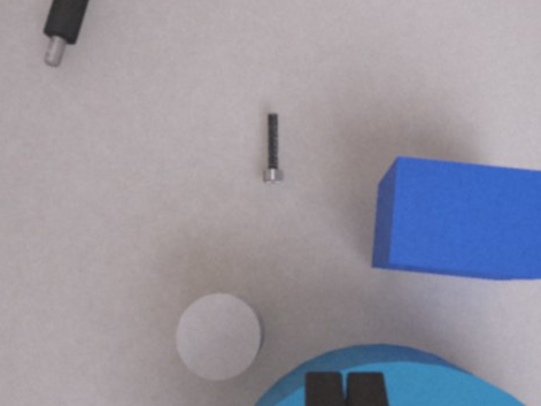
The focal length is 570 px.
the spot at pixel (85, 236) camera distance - 0.209 m
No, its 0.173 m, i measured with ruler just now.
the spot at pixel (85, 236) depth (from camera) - 0.173 m
